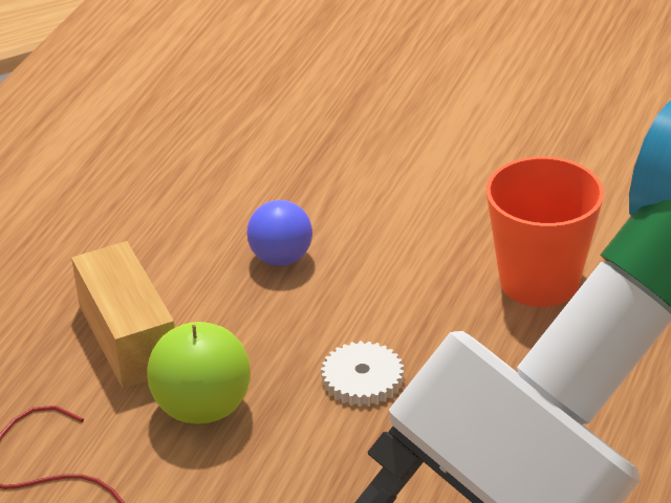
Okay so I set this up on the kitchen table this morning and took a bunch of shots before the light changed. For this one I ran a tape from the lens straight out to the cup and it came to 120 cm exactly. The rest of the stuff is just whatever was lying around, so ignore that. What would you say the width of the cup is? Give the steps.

Distance ≈ 120.0 cm, as given
Edges: (492, 231), (593, 231)
Apparent size = 593 − 492 = 101 px
Focal length ≈ 1680 px
Real size = distance × apparent size ÷ focal length = 120.0 × 101 ÷ 1680 = 7.2 cm
